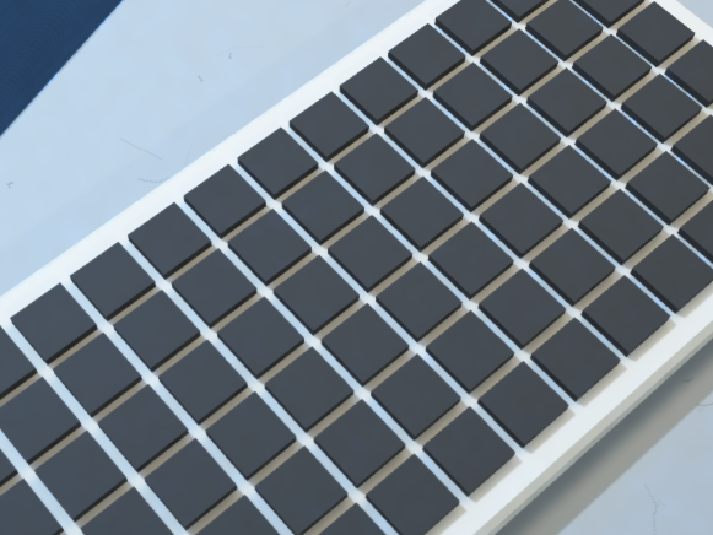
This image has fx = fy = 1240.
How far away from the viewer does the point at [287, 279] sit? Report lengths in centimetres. 32.5
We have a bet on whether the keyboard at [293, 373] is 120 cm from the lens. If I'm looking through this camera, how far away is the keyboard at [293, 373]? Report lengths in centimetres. 31.2
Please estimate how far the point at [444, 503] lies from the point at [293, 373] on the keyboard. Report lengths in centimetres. 5
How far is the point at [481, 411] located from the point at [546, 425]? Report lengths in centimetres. 1.6
